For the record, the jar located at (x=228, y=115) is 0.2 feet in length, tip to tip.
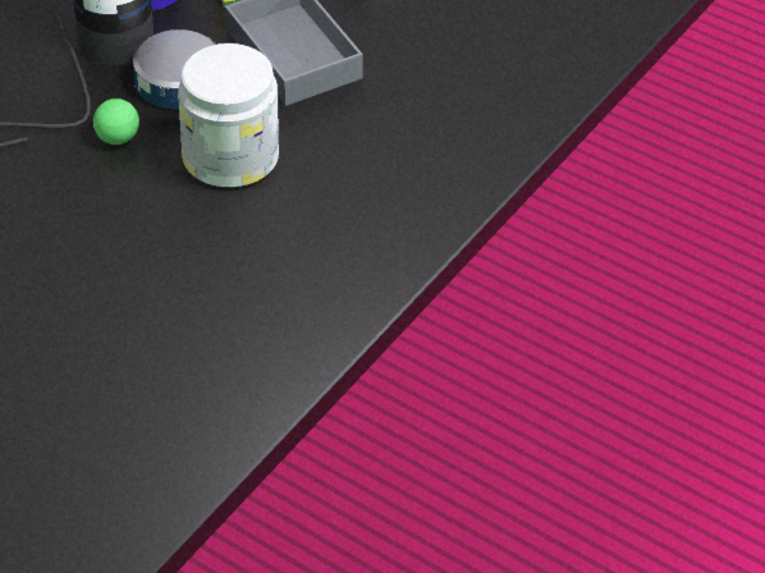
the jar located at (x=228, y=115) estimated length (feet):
0.2
